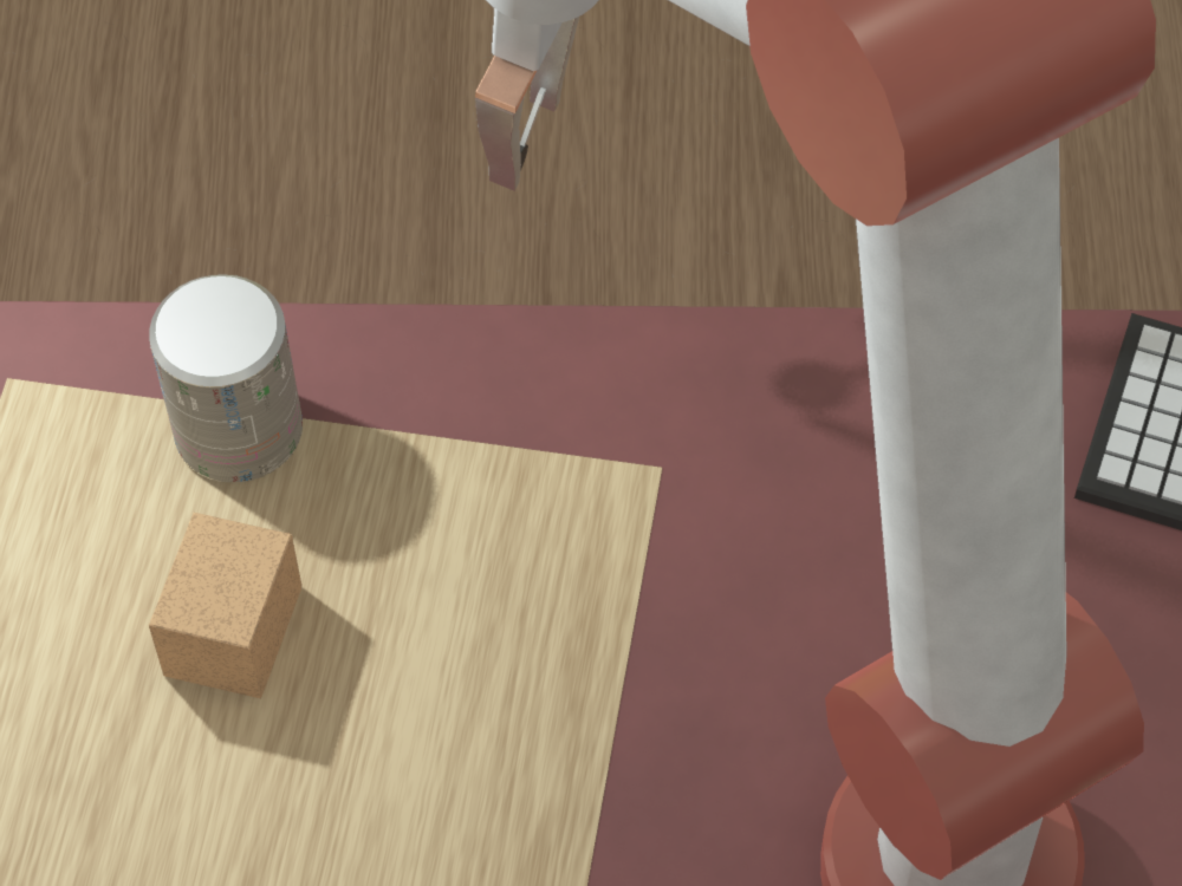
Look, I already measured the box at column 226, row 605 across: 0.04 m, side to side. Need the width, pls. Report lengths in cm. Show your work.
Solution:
Physical span = 4.0 cm (as stated)
Answer: 4.0 cm
